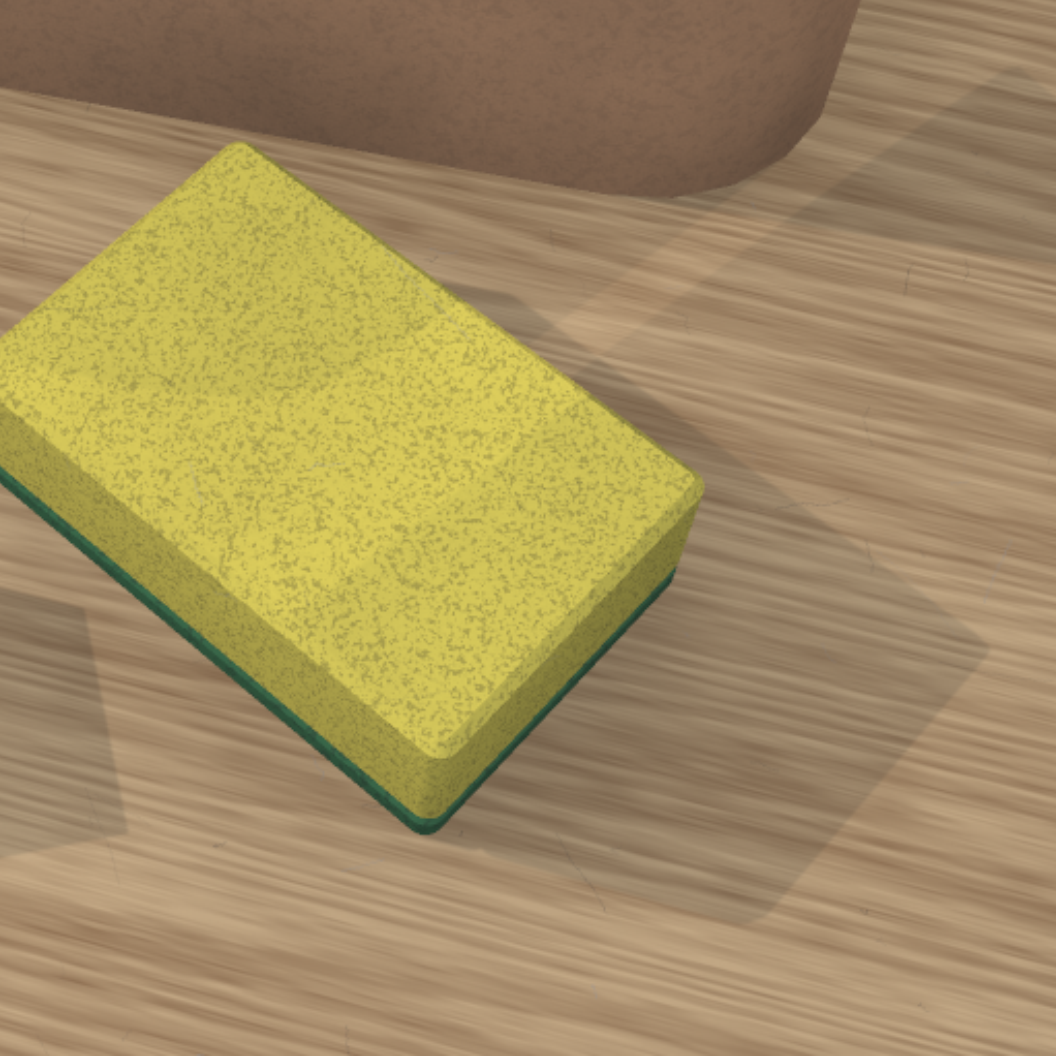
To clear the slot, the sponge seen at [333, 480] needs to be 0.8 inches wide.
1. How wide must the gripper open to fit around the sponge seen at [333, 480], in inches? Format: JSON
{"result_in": 2.9}
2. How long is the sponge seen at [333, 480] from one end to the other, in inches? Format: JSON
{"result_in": 4.3}
